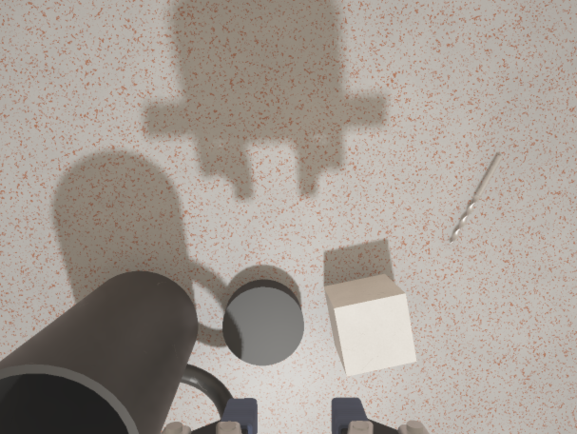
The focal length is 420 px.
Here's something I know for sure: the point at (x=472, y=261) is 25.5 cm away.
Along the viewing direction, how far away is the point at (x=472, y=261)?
25.5 cm.
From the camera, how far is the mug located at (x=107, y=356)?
14.9 cm.
